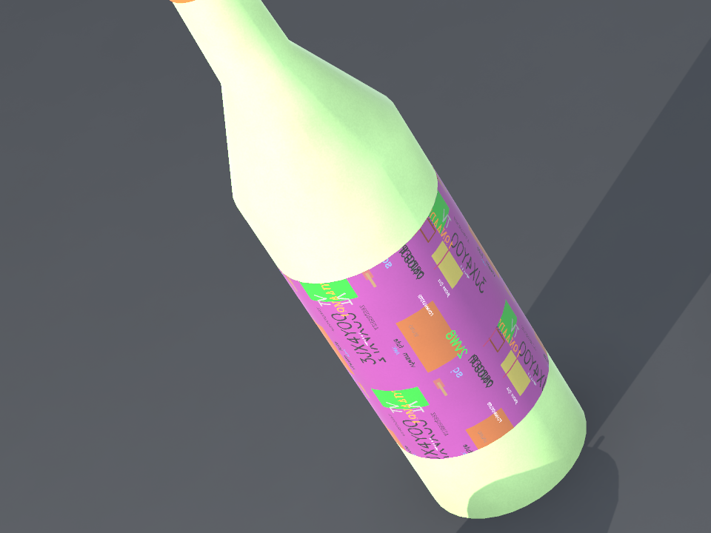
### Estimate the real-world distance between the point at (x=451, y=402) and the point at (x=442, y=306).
About 0.05 m.

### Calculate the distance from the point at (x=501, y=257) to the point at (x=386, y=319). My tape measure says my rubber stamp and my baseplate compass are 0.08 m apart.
About 0.21 m.

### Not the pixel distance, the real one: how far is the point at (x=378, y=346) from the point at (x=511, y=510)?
About 0.11 m.

